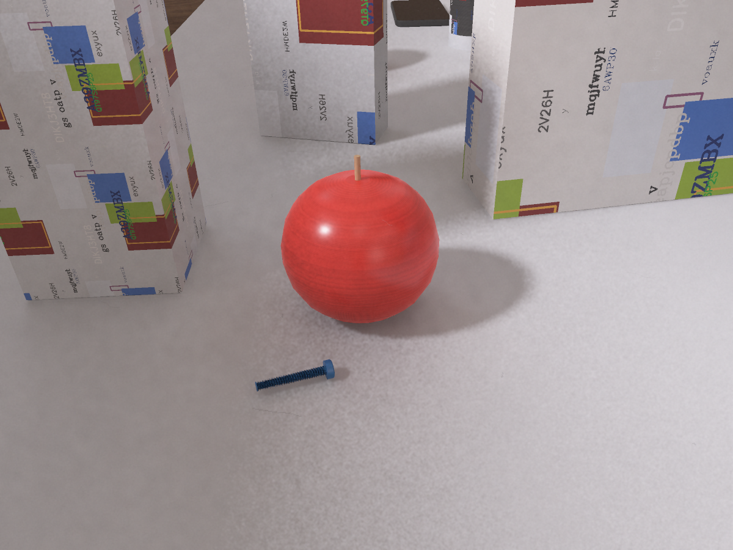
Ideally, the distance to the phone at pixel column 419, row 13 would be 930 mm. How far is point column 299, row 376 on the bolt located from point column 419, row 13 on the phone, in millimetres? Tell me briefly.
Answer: Straight line: 714 millimeters.
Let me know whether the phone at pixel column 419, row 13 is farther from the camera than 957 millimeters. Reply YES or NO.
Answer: NO
